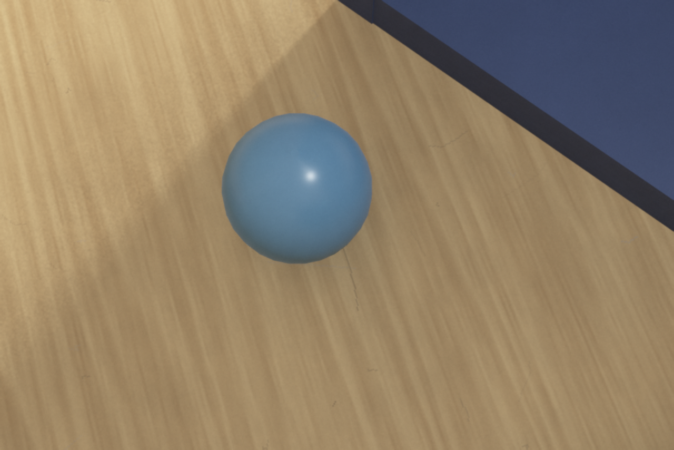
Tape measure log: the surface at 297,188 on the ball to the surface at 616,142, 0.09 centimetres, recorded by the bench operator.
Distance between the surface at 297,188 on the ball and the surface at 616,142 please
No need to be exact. Roughly 10 centimetres. The 0.09 centimetres figure must have the wrong number or unit.
